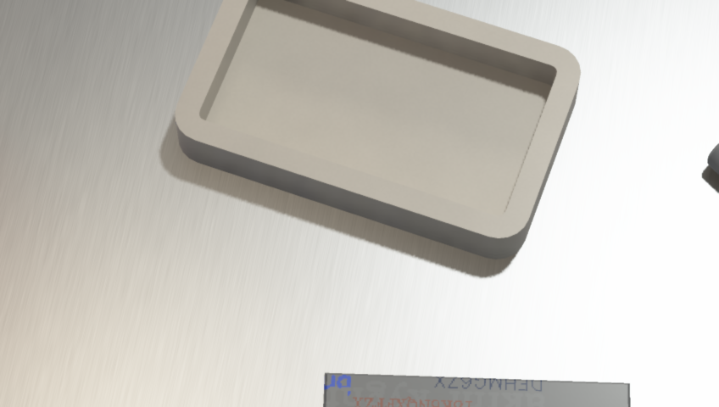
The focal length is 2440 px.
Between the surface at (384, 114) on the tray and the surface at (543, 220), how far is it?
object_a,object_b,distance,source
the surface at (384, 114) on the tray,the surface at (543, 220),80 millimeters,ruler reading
80 millimeters
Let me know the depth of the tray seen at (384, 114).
1013 millimeters
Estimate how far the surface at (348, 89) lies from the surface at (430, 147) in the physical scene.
43 millimeters
